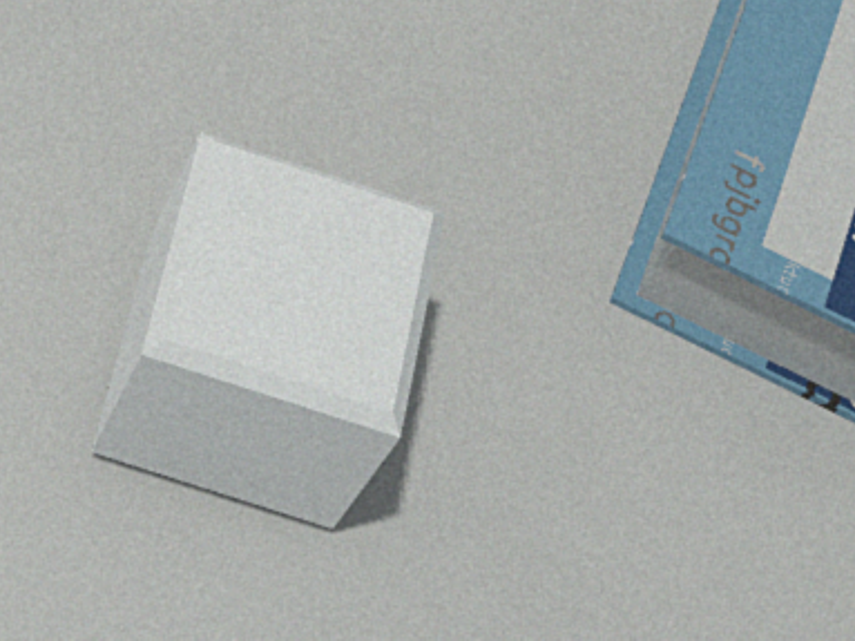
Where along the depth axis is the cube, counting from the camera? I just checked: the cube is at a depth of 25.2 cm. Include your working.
Distance from the camera = 25.2 cm (your figure)
No estimate is needed, so the answer is 25.2 cm.
